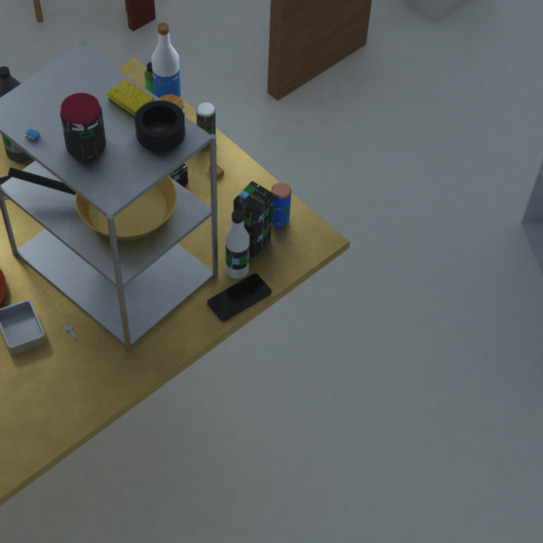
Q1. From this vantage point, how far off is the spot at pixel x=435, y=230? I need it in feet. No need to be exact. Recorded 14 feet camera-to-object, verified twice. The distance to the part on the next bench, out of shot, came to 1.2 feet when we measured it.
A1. 14 feet

